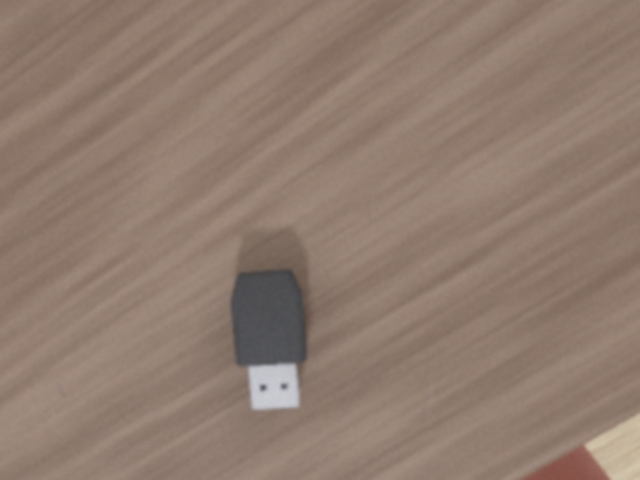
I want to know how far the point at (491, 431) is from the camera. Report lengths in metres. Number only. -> 0.234
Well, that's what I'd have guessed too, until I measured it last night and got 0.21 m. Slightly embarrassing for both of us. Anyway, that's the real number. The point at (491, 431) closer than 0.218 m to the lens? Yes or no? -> yes
